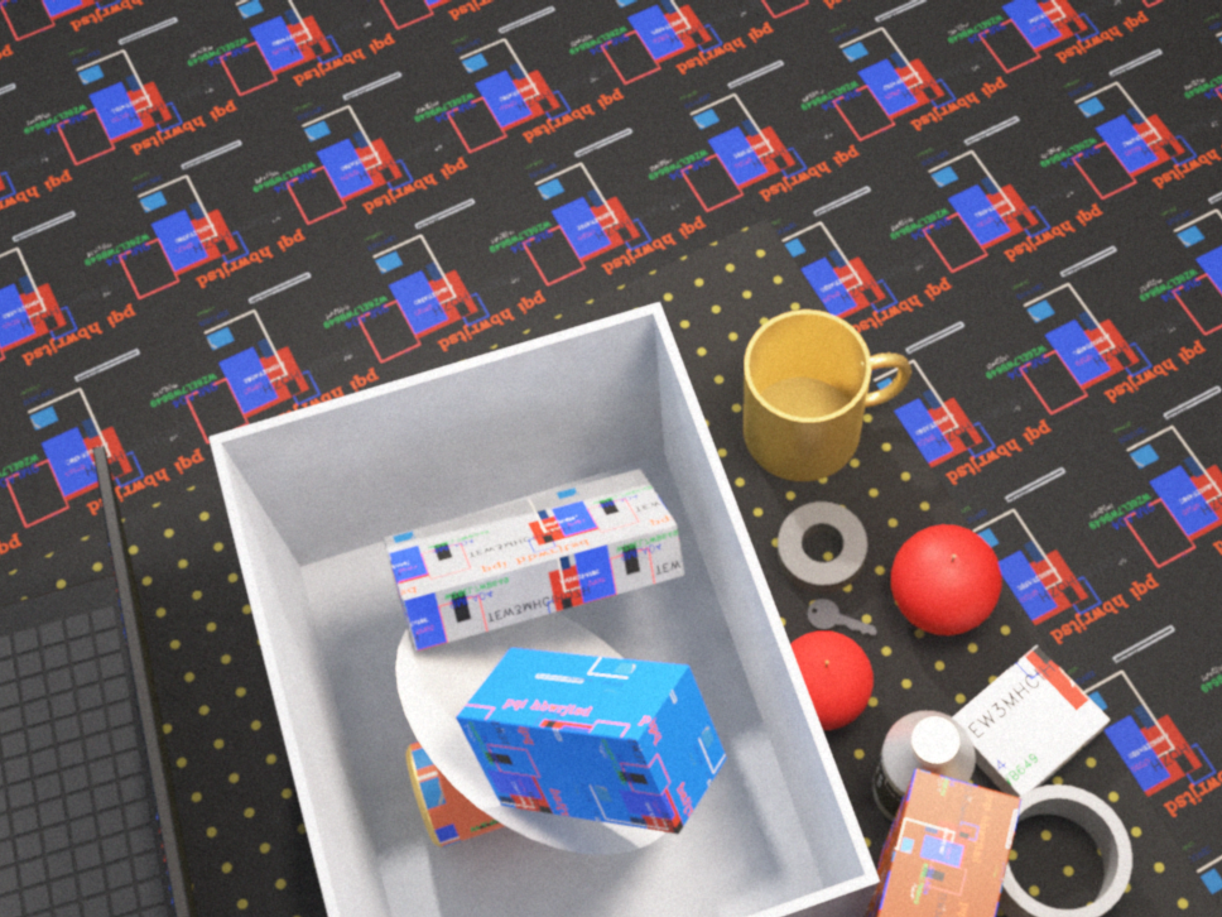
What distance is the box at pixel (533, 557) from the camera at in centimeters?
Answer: Approximately 107 centimeters.
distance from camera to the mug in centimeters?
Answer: Maybe 132 centimeters.
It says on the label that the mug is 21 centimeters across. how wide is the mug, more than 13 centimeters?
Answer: yes
